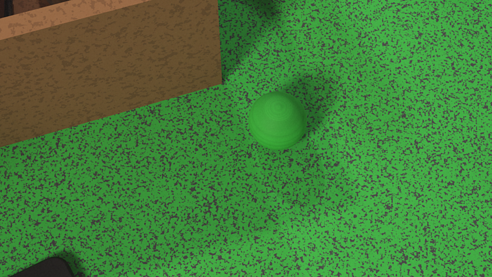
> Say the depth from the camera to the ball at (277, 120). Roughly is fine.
I'd say 57 centimeters.
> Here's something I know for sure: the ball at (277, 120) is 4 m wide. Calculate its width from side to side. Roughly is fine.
That 4 m doesn't fit this picture. I'd estimate 4 centimeters.
